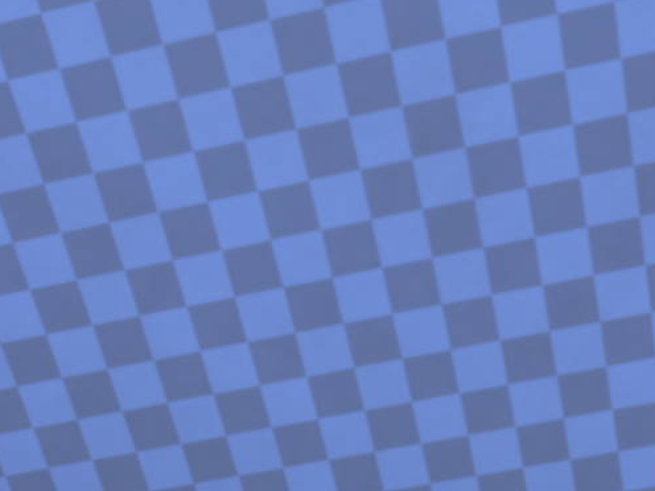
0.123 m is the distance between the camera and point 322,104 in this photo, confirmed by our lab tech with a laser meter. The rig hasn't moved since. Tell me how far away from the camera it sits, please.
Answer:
0.123 m.
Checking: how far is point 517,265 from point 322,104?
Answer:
Straight line: 0.045 m.
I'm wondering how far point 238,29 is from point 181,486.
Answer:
It comes to 0.09 m.
